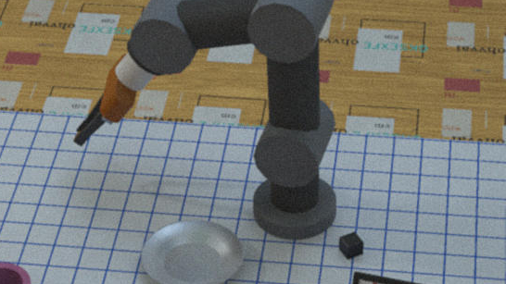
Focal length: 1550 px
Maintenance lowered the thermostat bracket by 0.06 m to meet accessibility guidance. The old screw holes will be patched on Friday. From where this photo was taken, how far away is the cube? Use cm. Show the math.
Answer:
Actual size ≈ 4.0 cm
Edges: (339, 250), (362, 241)
Apparent size = sqrt((362 - 339)^2 + (250 - 241)^2) = 25 px
Distance from the camera = focal length * actual size / apparent size = 1550 * 4.0 / 25 = 248.0 cm
